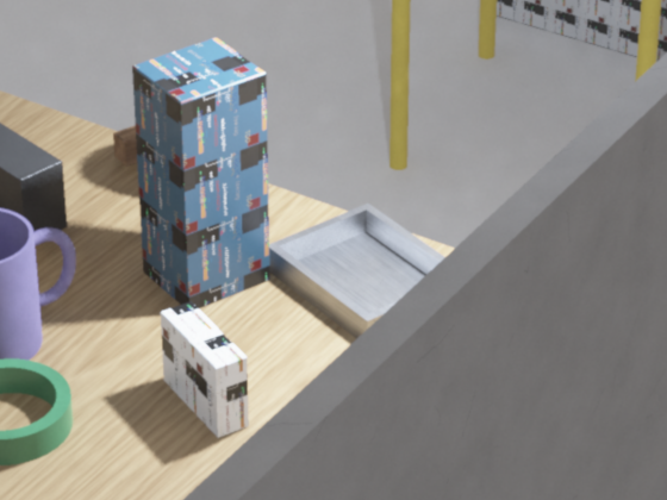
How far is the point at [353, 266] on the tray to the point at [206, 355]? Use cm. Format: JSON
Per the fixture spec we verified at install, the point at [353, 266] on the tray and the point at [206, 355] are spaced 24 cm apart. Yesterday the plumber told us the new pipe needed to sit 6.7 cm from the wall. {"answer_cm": 24}
